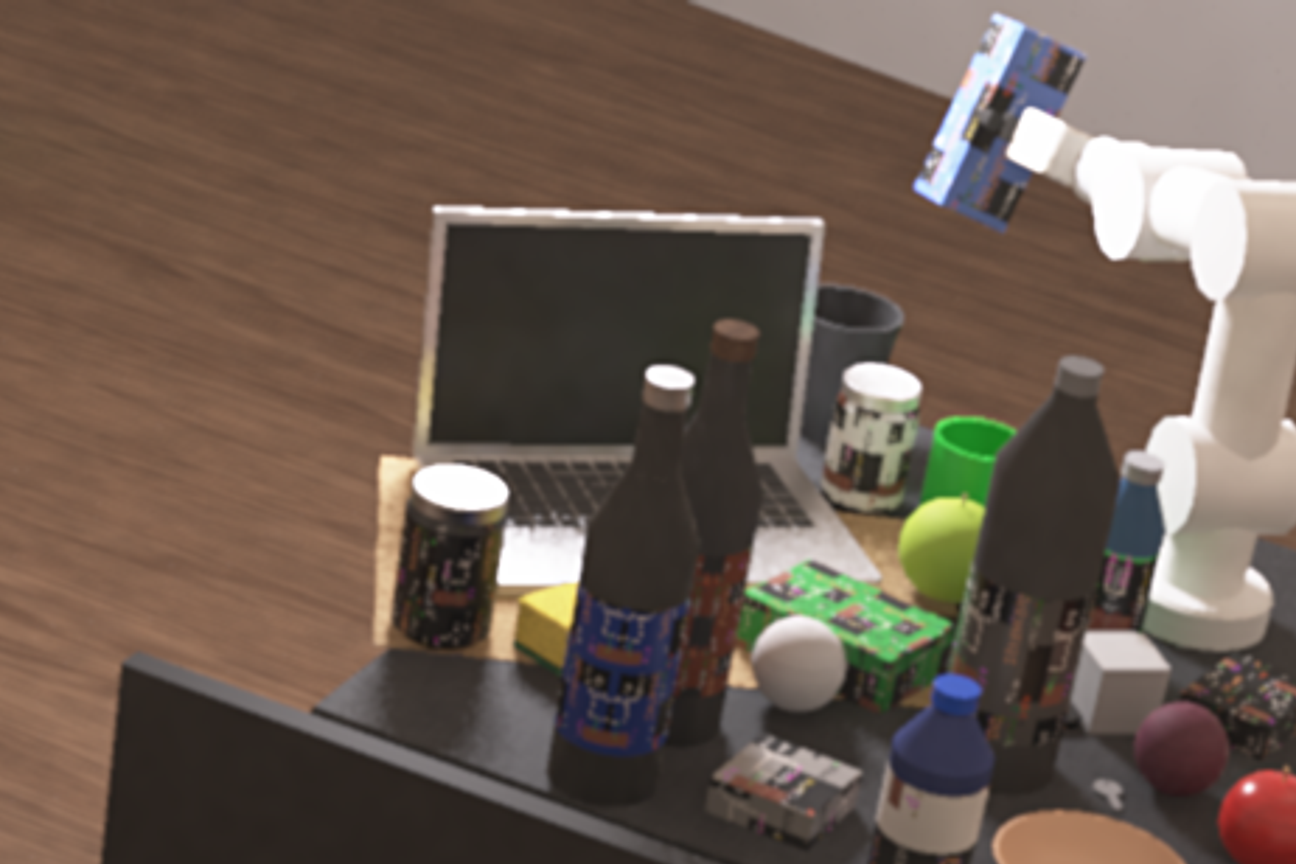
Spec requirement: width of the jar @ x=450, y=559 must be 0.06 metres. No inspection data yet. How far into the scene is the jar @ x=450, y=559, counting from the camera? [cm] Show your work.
Actual size ~ 7.3 cm
Opposite edges: (398, 551), (501, 565)
Apparent size = sqrt((501 - 398)**2 + (565 - 551)**2) = 104 px
Focal length ~ 3900 px
Depth = focal length * actual size / apparent size = 3900 * 7.3 / 104 = 273.8 cm
